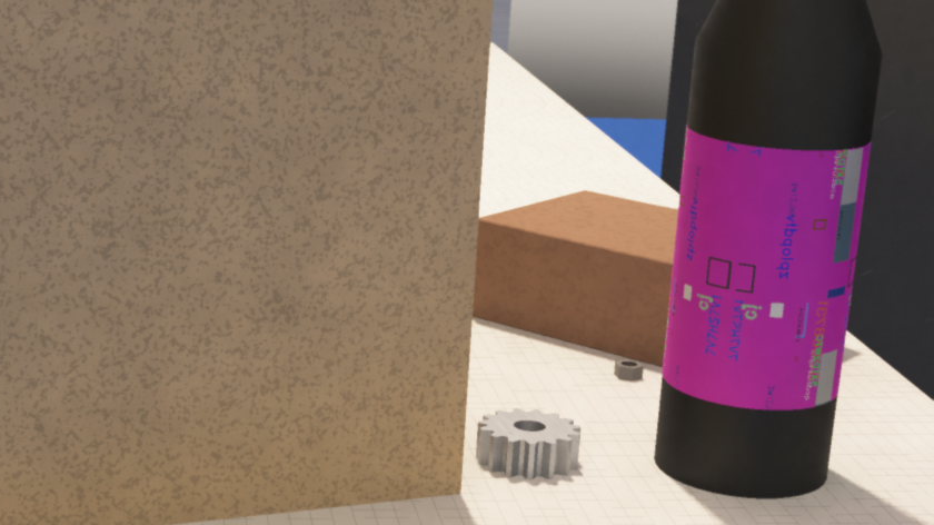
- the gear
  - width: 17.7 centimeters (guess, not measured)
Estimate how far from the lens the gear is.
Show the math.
Physical span ~ 4.4 cm
Endpoints: (477, 440), (578, 447)
Span in pixels = sqrt((578 - 477)**2 + (447 - 440)**2) = 101 px
Focal length ~ 1840 px
Distance = focal length * physical span / span in pixels = 1840 * 4.4 / 101 = 80.2 cm
